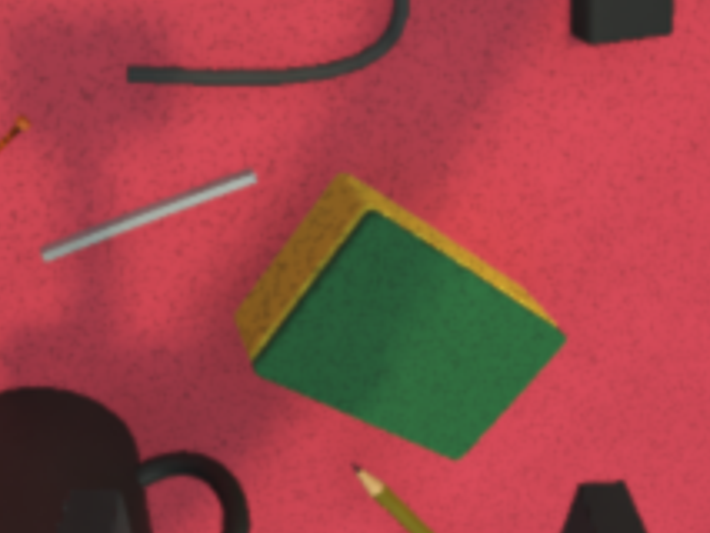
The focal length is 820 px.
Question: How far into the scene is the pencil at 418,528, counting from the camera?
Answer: approx. 38.6 cm

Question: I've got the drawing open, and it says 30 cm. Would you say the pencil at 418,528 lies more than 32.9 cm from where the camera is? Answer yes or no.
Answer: no

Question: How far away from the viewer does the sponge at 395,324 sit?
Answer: approx. 21.8 cm

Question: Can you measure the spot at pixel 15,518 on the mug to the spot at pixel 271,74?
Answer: approx. 12.6 cm

